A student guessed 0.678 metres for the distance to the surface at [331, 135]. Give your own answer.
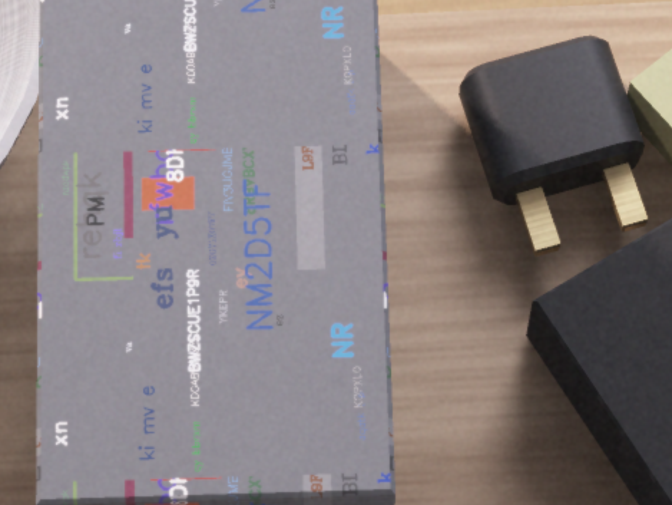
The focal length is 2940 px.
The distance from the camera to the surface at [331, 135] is 0.504 metres.
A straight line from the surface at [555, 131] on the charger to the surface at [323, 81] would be 0.203 metres long.
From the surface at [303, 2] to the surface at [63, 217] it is 0.057 metres.
